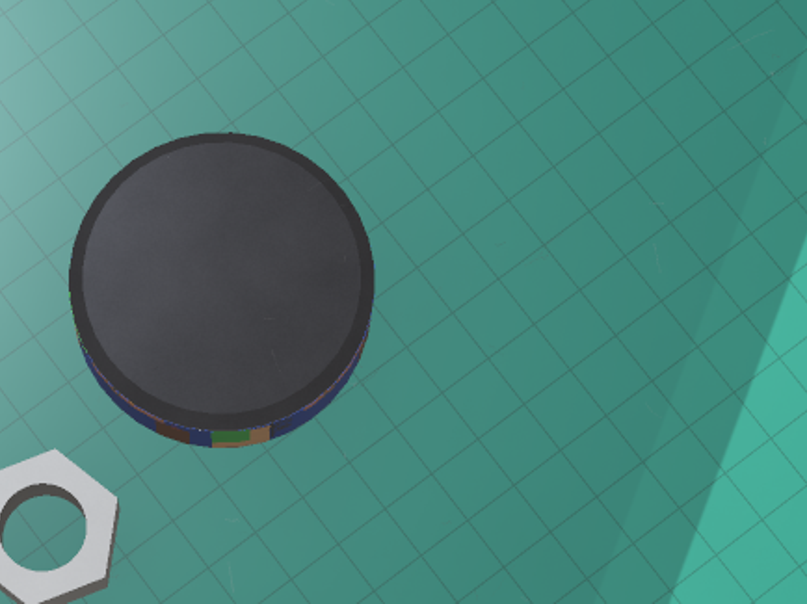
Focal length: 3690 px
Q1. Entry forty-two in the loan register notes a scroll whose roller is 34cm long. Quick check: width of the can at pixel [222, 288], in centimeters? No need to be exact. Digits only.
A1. 8

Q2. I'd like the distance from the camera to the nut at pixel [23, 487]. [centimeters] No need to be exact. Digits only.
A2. 102

